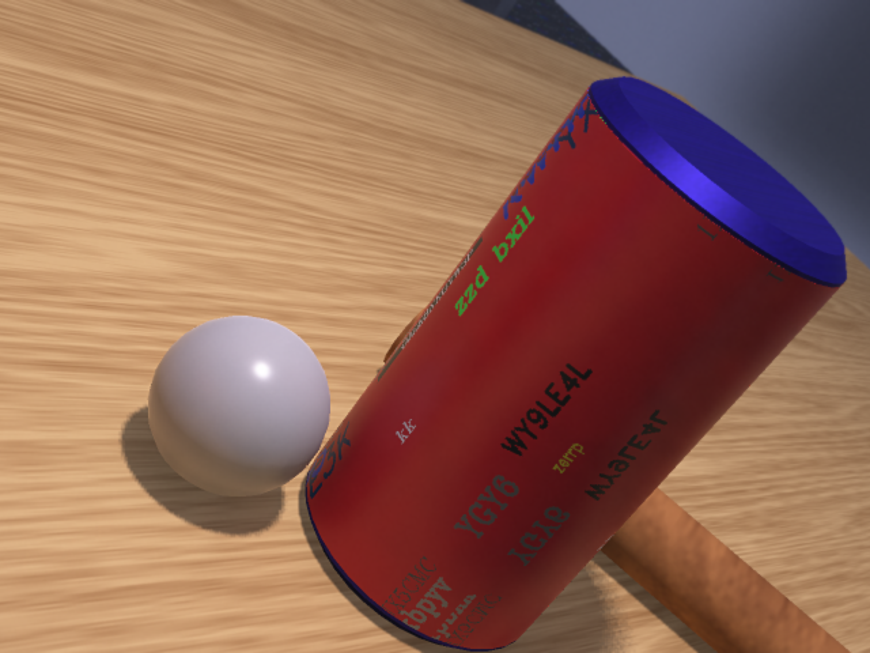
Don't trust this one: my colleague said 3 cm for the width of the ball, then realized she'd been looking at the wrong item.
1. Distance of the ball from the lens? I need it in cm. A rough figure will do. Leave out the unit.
25
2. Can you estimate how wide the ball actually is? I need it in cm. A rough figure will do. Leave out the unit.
4
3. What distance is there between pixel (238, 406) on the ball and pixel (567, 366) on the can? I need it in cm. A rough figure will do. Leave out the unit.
7
